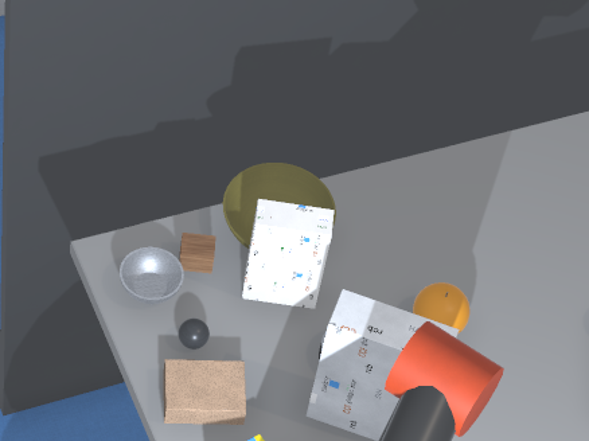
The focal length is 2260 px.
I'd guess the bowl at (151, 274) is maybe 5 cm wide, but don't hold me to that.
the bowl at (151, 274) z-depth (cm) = 292
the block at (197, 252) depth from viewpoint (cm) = 291
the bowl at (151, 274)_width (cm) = 8
